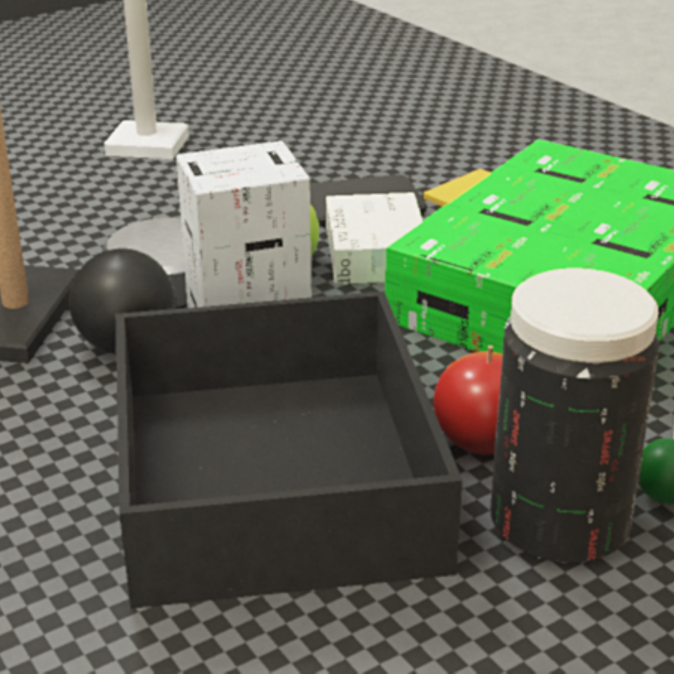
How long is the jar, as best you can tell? Around 147 millimetres, longest side.
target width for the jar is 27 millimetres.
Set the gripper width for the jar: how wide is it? Approximately 71 millimetres.
